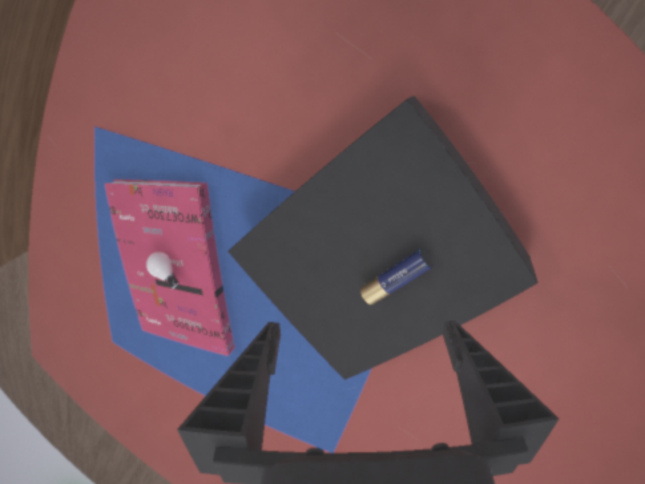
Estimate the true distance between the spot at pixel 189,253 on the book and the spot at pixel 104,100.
18 cm
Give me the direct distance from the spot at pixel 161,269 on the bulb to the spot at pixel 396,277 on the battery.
22.2 cm
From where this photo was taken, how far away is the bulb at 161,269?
34.5 cm
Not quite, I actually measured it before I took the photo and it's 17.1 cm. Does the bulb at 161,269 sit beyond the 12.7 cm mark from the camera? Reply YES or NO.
YES
